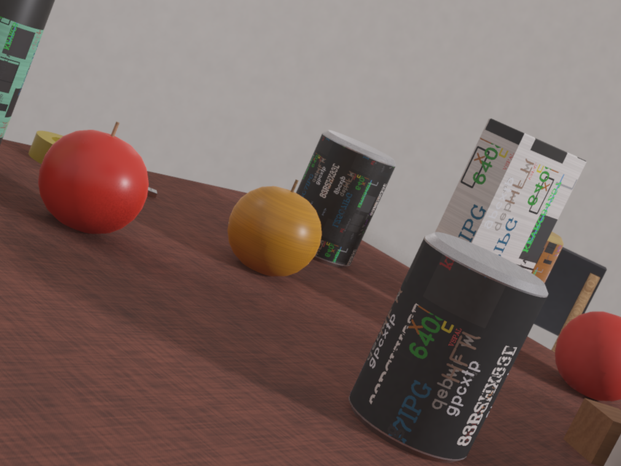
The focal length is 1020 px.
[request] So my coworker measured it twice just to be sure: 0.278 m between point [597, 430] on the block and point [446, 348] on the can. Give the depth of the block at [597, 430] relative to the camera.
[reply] 0.928 m.
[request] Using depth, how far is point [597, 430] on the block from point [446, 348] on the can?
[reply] 0.278 m.
